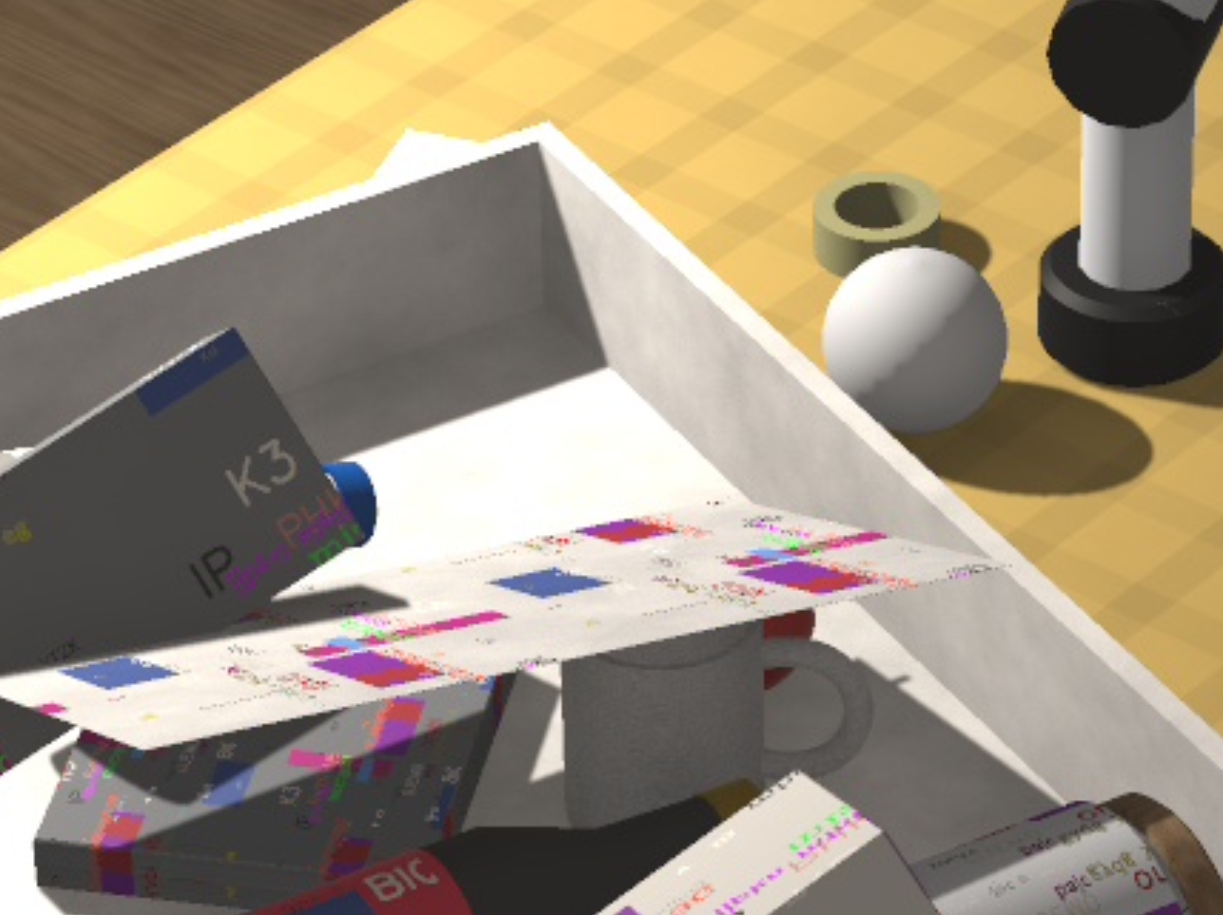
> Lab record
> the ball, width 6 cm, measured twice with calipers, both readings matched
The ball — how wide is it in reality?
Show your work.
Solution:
Physical span ~ 6.0 cm (as stated)
Answer: 6.0 cm
